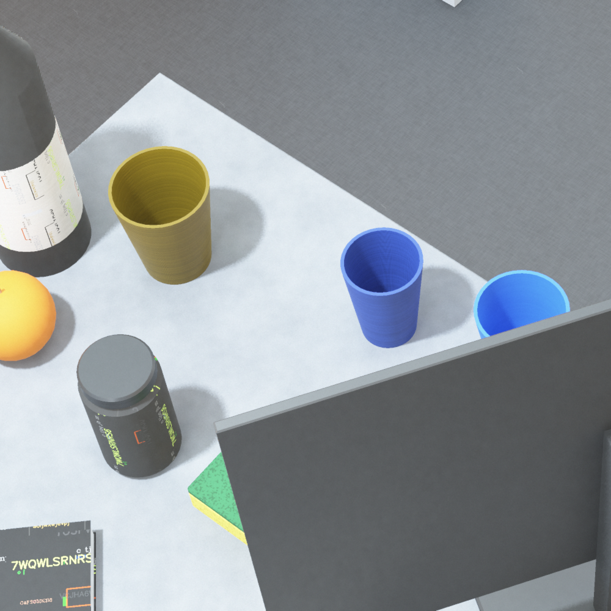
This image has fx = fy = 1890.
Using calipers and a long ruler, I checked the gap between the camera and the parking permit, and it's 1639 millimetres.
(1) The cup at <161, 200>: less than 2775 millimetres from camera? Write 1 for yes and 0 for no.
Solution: 1
